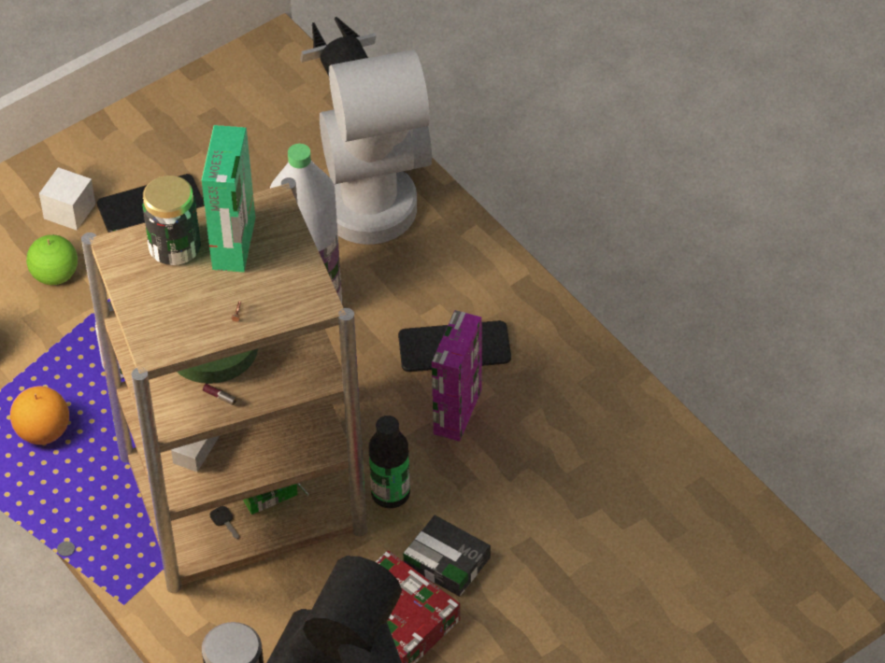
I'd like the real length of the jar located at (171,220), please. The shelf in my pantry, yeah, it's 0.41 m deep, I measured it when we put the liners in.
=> Somewhere around 0.11 m.
